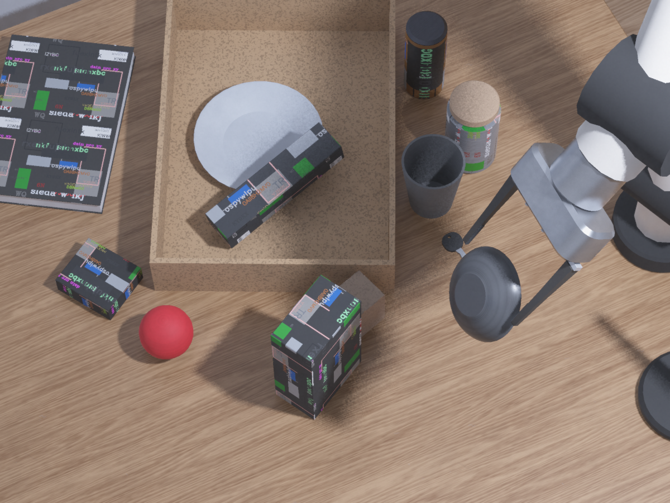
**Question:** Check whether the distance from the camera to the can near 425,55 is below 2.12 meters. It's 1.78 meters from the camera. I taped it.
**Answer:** yep

